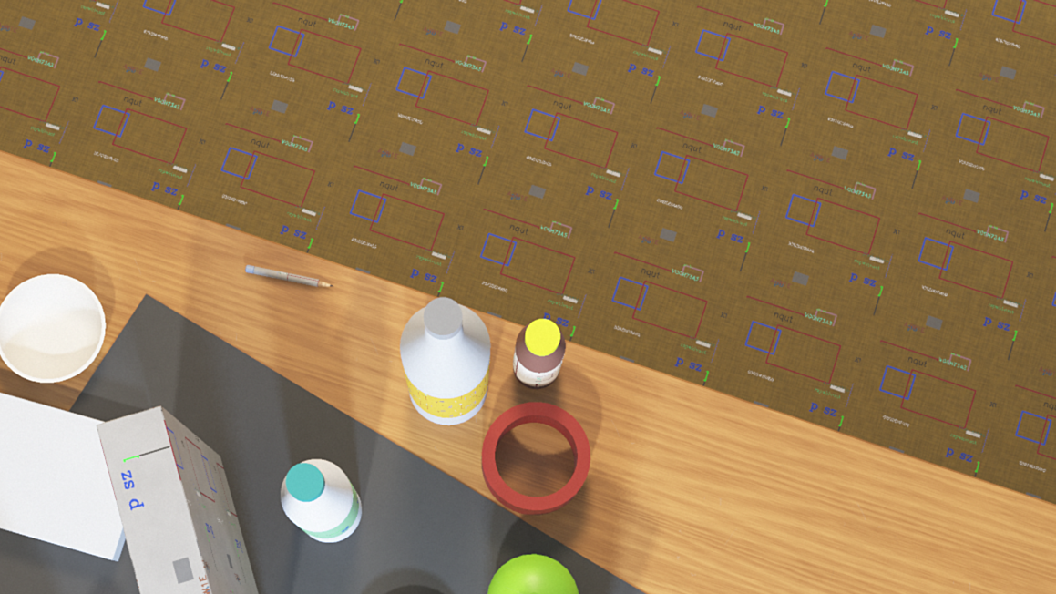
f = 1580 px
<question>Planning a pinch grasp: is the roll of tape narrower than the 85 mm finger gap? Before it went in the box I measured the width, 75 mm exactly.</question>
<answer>yes</answer>
